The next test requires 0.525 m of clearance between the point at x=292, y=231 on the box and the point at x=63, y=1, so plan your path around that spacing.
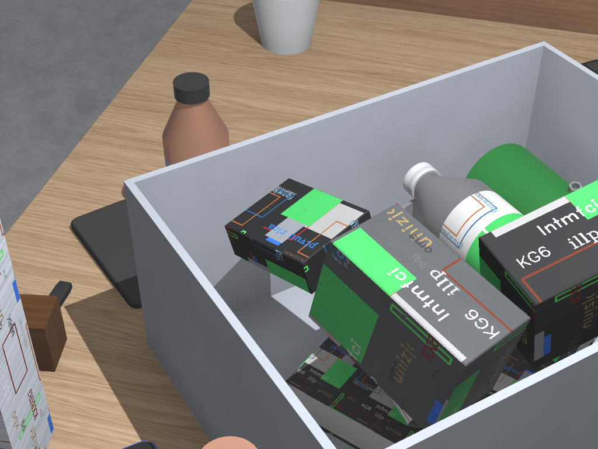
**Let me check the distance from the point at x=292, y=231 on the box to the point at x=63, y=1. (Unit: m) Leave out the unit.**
2.127

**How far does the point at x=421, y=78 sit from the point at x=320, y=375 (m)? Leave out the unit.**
0.507

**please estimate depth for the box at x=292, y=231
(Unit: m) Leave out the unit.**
0.69

